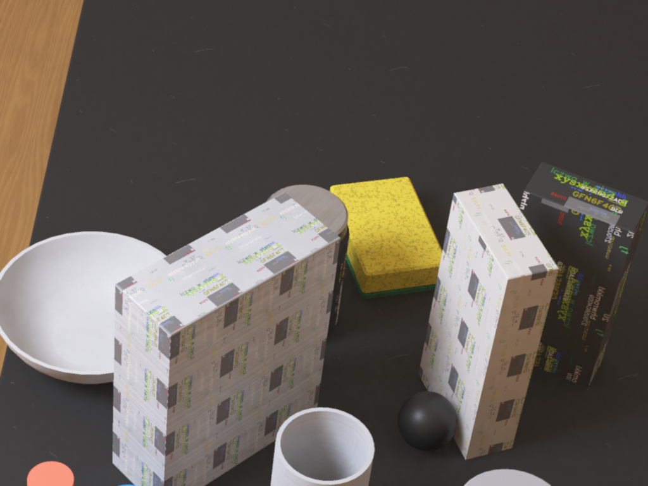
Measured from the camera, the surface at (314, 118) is 161.4 centimeters away.
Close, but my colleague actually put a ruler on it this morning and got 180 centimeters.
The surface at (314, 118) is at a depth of 180 centimeters.
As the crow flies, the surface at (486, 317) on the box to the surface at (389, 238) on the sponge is 25.8 centimeters.
